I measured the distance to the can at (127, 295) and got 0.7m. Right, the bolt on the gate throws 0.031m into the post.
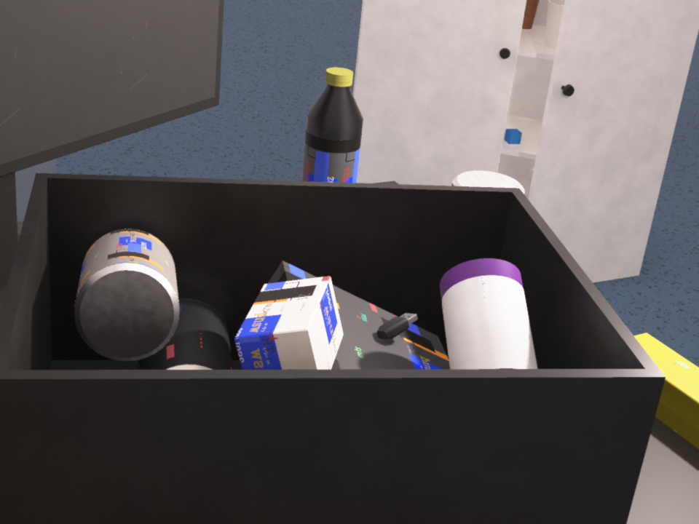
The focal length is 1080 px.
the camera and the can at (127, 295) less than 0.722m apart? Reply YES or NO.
YES

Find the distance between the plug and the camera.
0.748m

